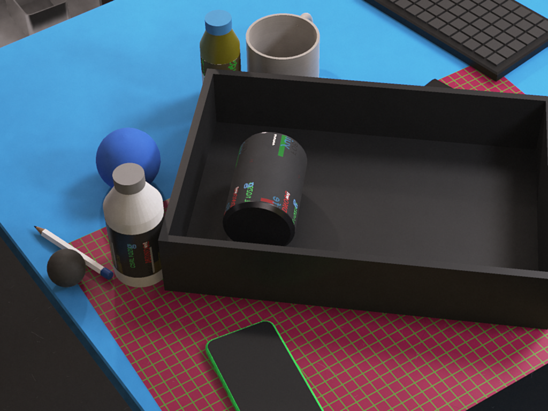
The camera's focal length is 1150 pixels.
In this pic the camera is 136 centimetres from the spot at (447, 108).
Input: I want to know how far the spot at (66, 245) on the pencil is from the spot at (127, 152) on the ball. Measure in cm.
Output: 12.5 centimetres
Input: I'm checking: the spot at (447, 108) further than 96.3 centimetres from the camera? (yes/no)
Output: Yes
